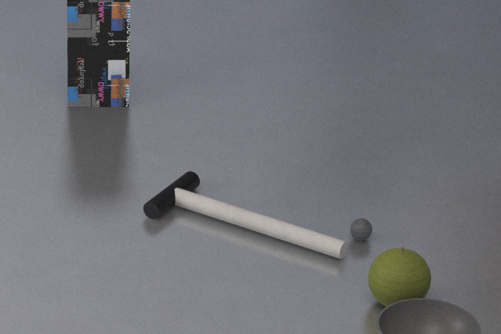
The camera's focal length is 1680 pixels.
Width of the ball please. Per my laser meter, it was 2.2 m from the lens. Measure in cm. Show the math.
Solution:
Depth ~ 220.0 cm (given)
Edges: (350, 229), (371, 229)
Apparent size = 371 - 350 = 21 px
Real size = depth * apparent size / focal length = 220.0 * 21 / 1680 = 2.8 cm
